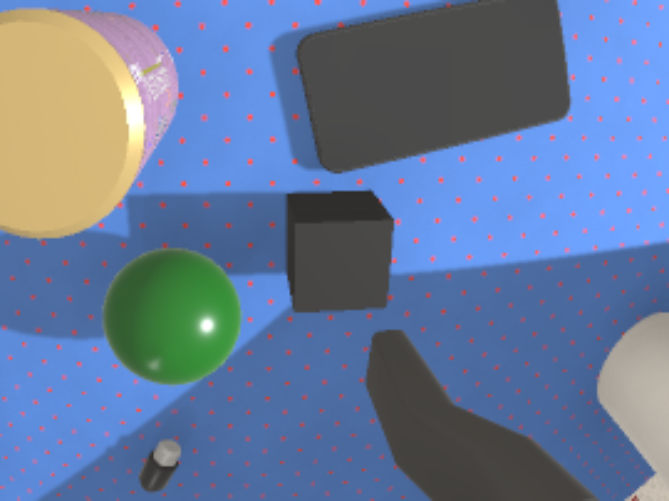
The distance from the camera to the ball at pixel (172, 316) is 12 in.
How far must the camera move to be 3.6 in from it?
8.4 in
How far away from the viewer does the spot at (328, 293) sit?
around 13.5 in
